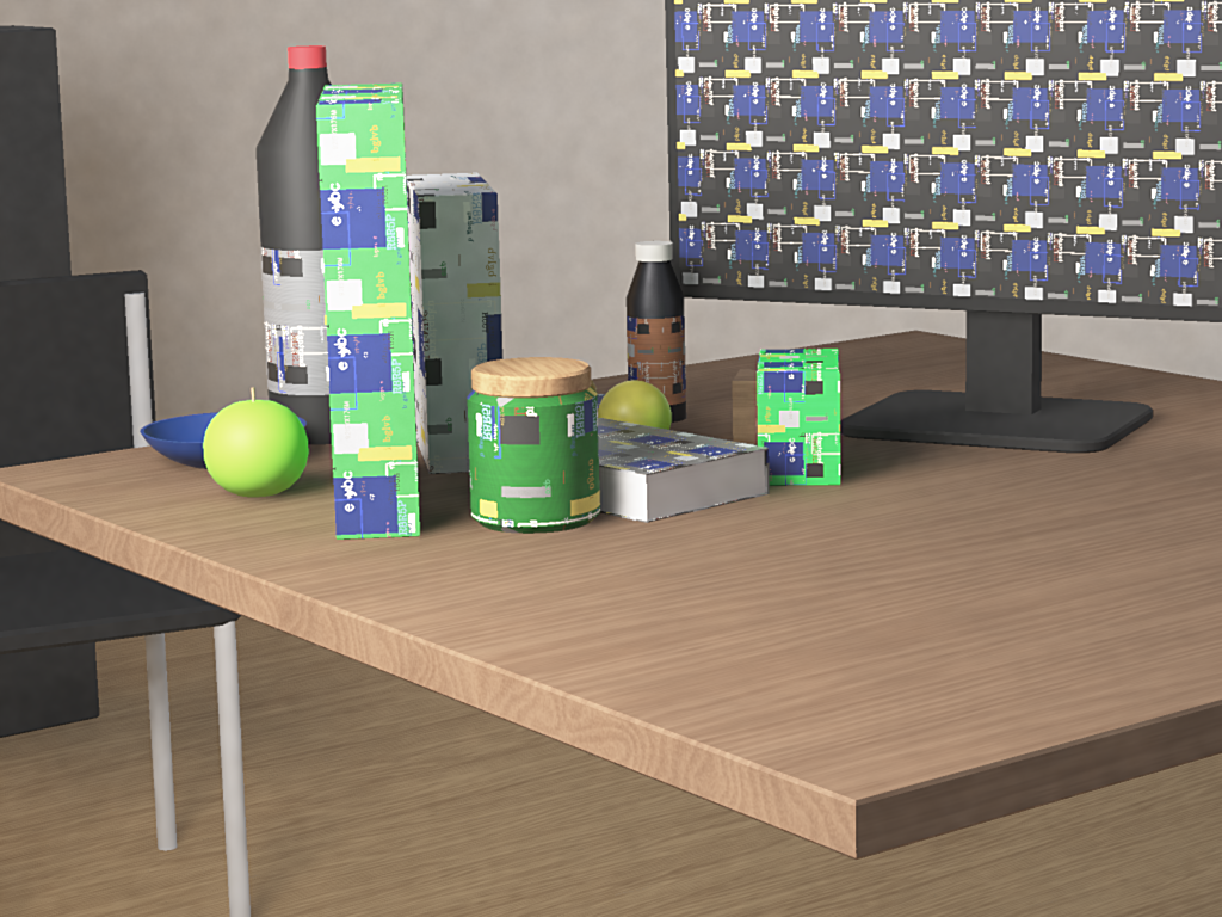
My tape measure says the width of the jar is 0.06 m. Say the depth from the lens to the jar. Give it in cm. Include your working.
Actual span = 6.0 cm (given)
Opposite edges: (469, 447), (597, 443)
Span in pixels = √((597 - 469)² + (447 - 443)²) = 128 px
Focal length ≈ 2800 px
Distance from the camera = focal length × actual span / span in pixels = 2800 × 6.0 / 128 = 131.2 cm
